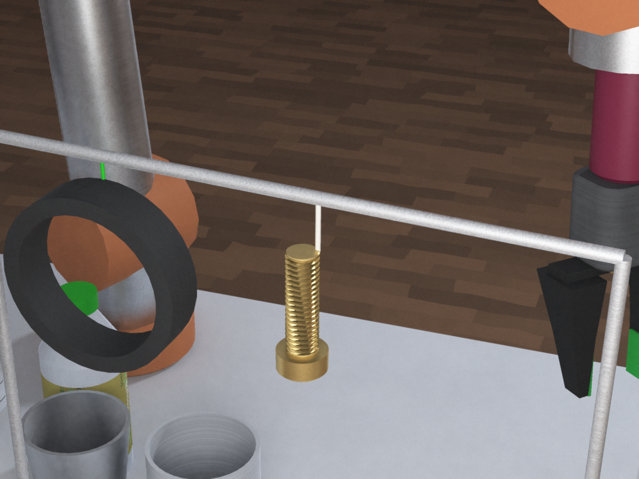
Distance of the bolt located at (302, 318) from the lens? The bolt located at (302, 318) sits about 22.2 inches away.
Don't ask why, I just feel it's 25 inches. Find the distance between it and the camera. Roughly 22.2 inches.
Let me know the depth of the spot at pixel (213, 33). The depth is 148.5 inches.
